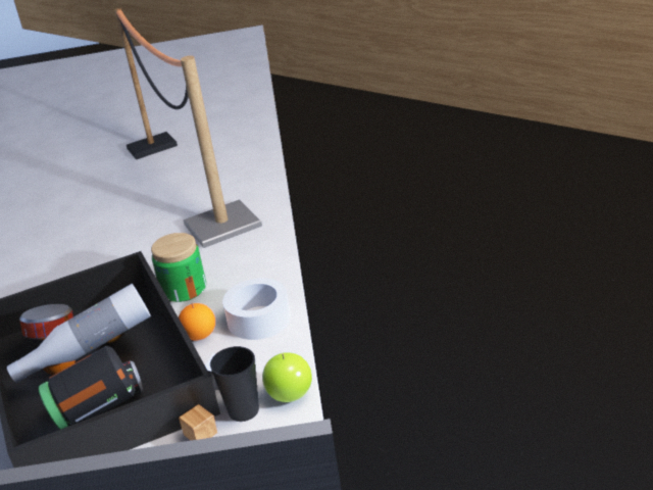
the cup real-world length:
0.11 m
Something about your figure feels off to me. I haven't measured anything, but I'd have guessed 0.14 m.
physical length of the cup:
0.11 m
